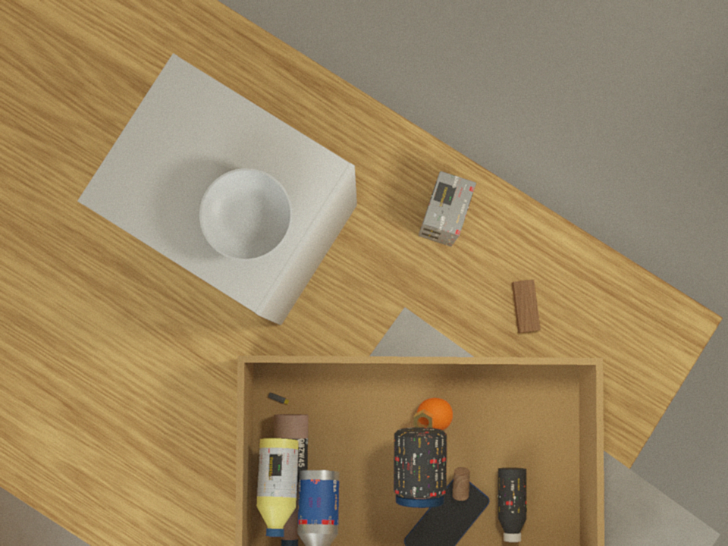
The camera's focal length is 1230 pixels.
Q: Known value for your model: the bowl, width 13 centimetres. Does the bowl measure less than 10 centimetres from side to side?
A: nope
